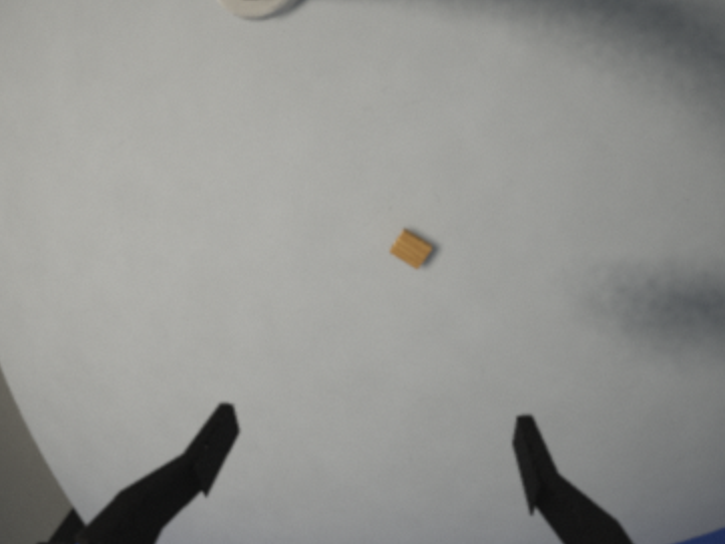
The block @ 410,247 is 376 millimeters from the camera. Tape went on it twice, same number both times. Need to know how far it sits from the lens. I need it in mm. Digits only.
376
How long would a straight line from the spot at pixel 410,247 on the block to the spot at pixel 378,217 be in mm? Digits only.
40
